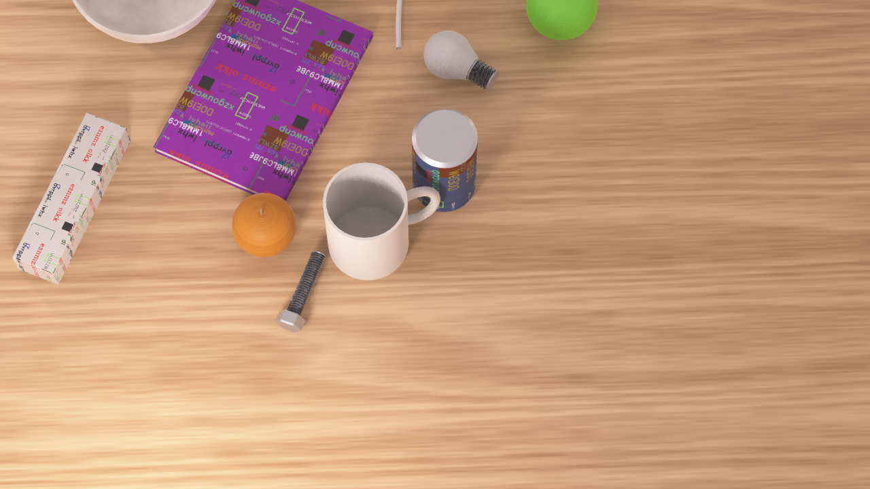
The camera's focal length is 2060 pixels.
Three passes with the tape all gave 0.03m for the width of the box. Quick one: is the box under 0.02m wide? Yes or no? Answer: No
